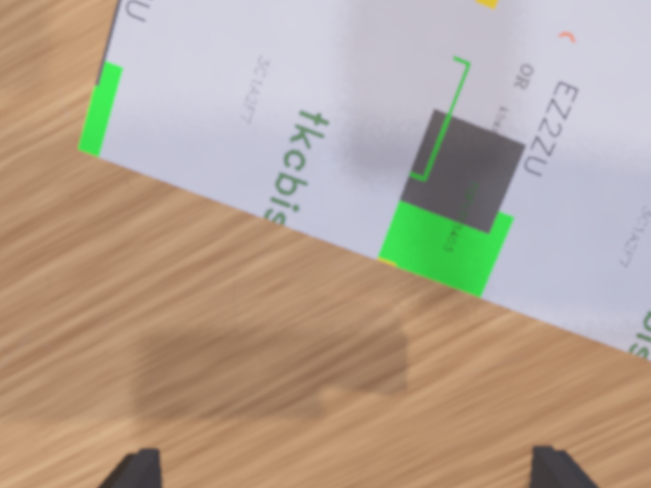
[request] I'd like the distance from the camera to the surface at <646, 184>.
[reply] 8.5in.
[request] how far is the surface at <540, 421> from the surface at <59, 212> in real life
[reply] 7.8in.
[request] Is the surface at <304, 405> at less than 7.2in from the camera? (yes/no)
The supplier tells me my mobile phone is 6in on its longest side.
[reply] No.
